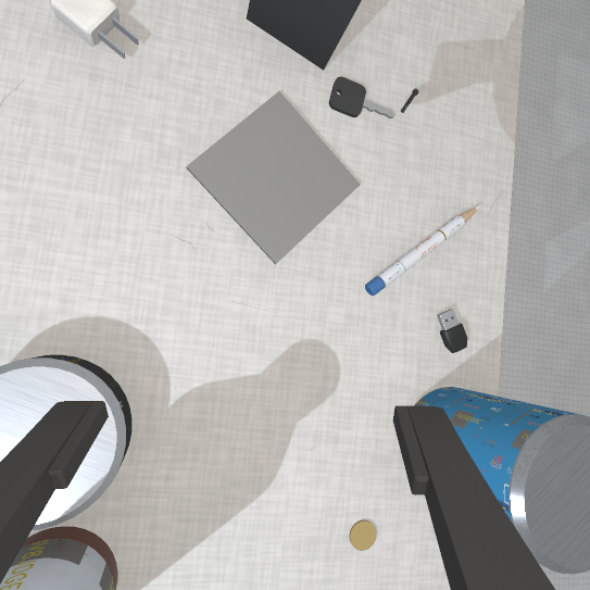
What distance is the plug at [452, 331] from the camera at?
30.6 cm.
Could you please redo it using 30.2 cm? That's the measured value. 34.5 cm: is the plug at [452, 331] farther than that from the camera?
No.
